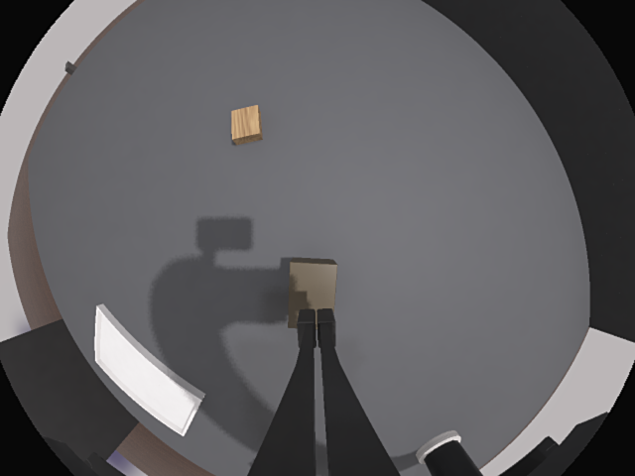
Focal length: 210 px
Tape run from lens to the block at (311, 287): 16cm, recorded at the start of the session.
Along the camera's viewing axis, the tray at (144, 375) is 18.5cm out.
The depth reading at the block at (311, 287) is 16cm.
